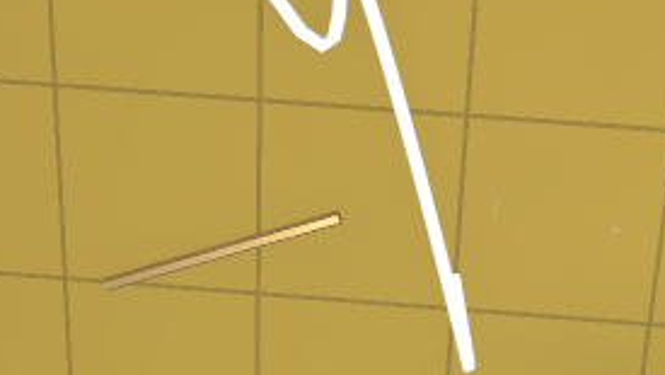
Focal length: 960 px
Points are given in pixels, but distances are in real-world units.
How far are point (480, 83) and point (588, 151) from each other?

Close to 1 in.

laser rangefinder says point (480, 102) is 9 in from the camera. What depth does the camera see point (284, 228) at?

The camera is 10 in from point (284, 228).

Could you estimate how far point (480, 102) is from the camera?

I'll go with the given 9 in.

